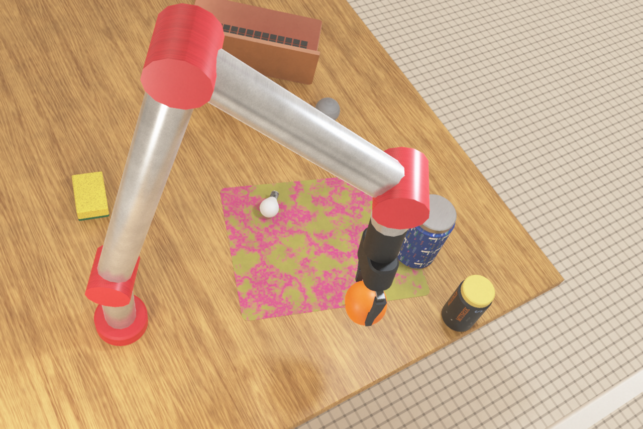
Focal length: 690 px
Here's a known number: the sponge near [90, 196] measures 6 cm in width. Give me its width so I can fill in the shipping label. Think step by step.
Actual size = 6.0 cm (from the question)
There's nothing to calculate: the width is 6.0 cm.
